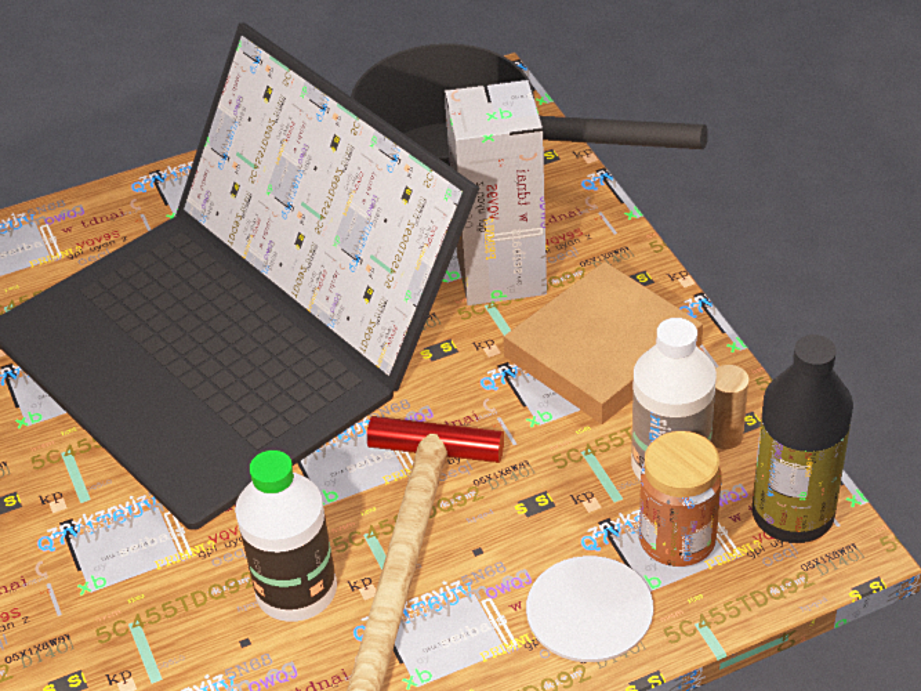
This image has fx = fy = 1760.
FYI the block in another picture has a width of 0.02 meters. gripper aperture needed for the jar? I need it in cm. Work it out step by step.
Distance ≈ 132.0 cm
Edges: (641, 497), (718, 500)
Size in the image = √((718 − 641)² + (500 − 497)²) = 77 px
Real size = distance × size in the image / focal length = 132.0 × 77 / 1760 = 5.8 cm
